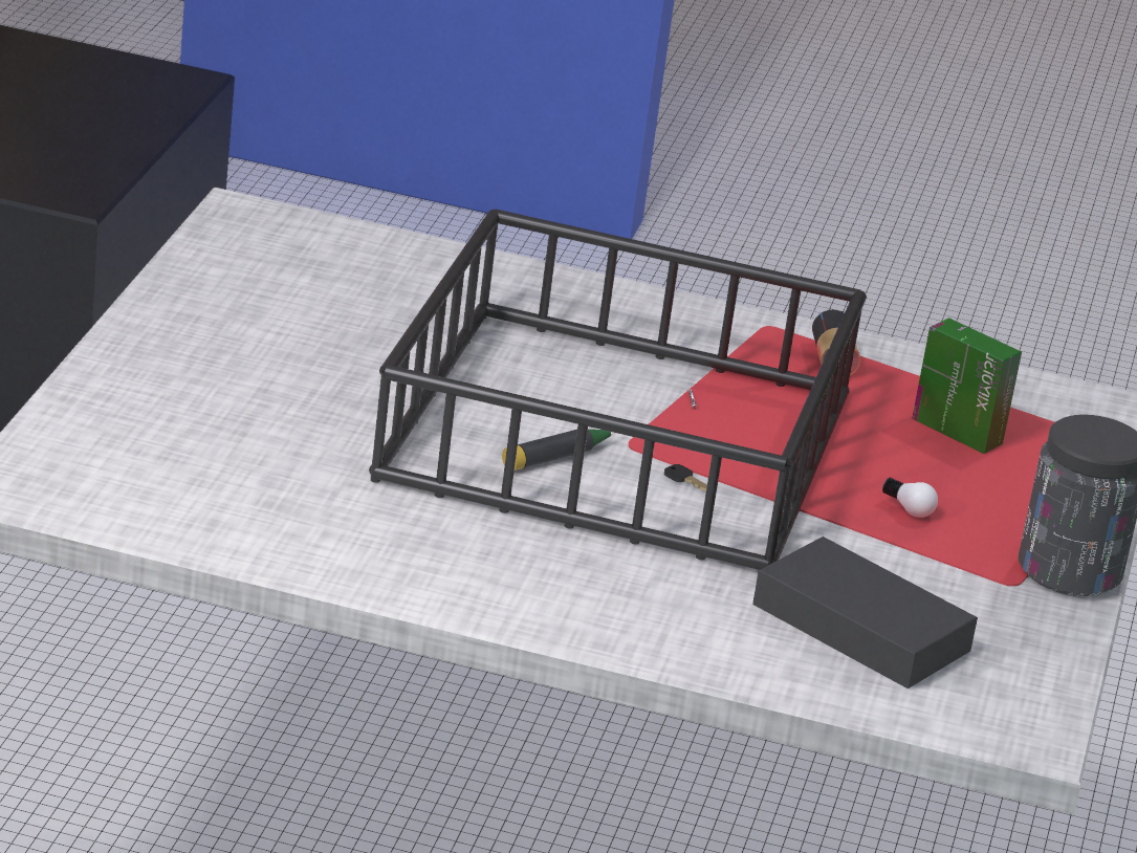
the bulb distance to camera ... 2.66m
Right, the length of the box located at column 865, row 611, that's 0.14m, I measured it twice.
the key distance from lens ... 2.49m
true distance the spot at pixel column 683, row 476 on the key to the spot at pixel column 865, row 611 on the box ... 0.23m
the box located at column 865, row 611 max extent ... 0.14m
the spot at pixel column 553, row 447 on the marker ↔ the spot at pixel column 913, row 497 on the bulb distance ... 0.26m
